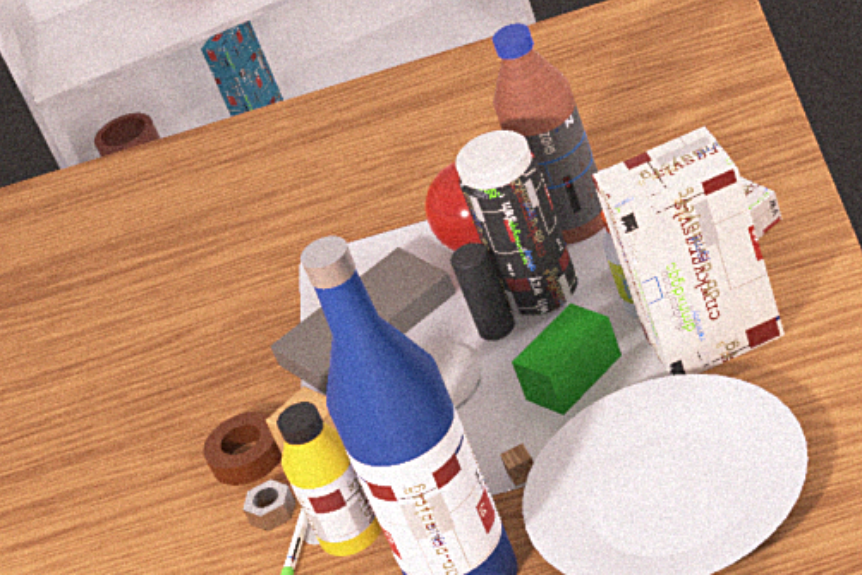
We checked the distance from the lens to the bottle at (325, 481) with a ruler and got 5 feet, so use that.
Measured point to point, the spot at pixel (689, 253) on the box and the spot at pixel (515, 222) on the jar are 0.5 feet apart.
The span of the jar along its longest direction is 0.5 feet.
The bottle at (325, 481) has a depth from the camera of 5 feet.
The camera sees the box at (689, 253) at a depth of 5.1 feet.
